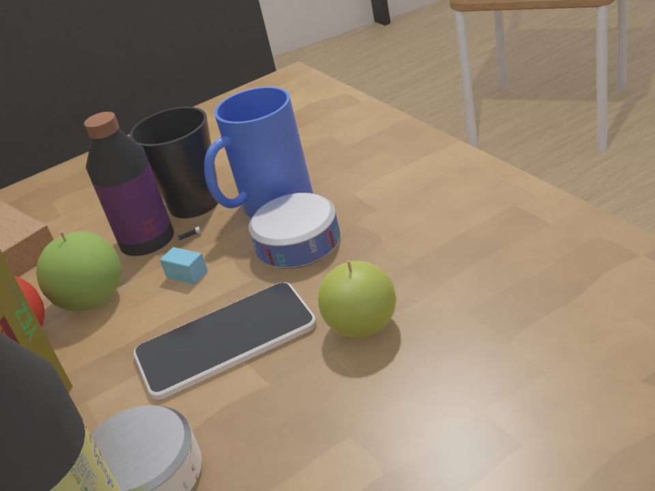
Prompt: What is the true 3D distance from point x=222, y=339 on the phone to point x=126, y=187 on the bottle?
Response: around 7.9 inches

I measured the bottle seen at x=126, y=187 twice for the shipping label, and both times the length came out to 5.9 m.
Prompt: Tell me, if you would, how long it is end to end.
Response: I think there's been a mix-up: it looks like 5.9 inches, not 5.9 m.

